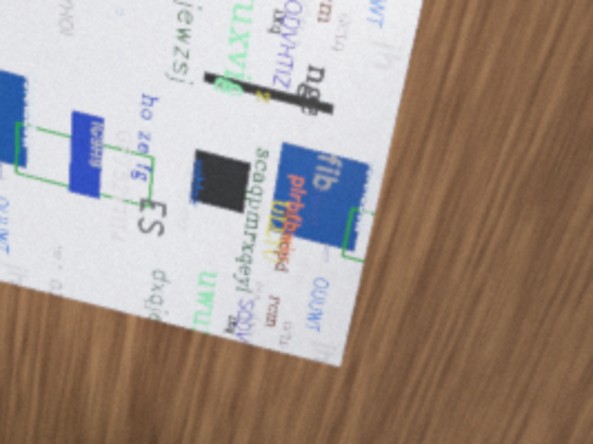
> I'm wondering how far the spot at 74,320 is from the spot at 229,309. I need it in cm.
about 4.1 cm
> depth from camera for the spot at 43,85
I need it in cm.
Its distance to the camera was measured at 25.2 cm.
25.2 cm
